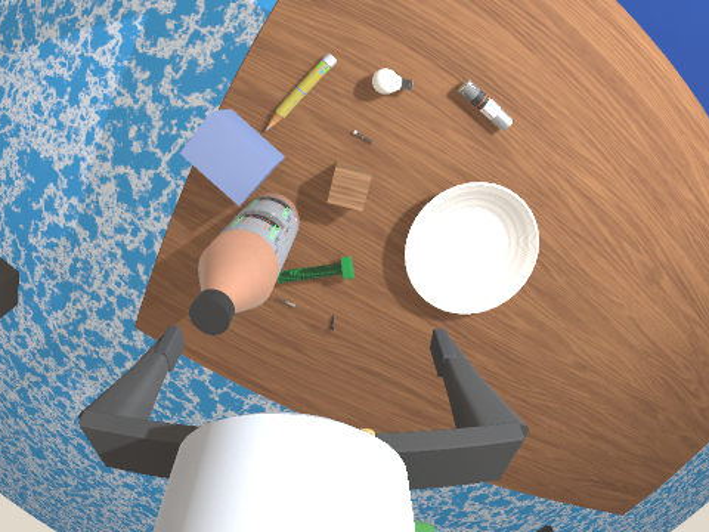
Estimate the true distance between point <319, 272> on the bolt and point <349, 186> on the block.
It comes to 113 mm.
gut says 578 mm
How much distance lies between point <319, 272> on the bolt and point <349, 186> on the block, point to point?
roughly 113 mm
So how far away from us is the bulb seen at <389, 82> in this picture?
About 350 mm.
